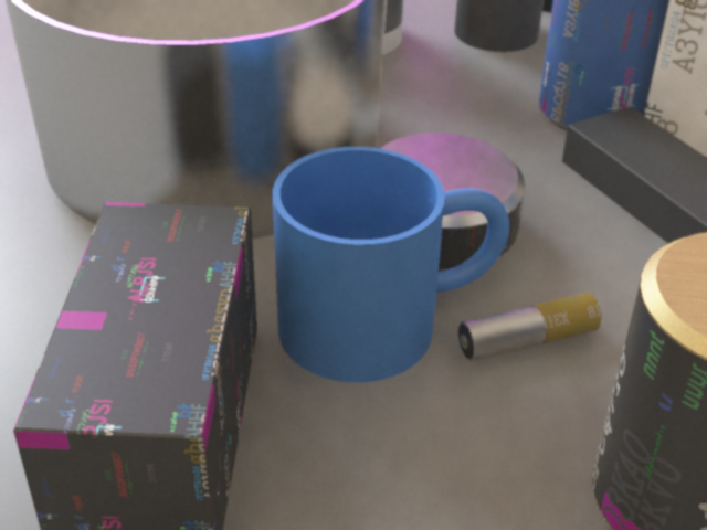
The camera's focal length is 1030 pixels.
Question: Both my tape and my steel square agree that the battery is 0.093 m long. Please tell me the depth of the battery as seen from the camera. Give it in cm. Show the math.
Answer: Physical size ~ 9.3 cm (as stated)
Edge pixels: (460, 342), (600, 309)
Size in pixels = sqrt((600 - 460)**2 + (342 - 309)**2) = 144 px
Distance from the camera = focal length * physical size / size in pixels = 1030 * 9.3 / 144 = 66.5 cm
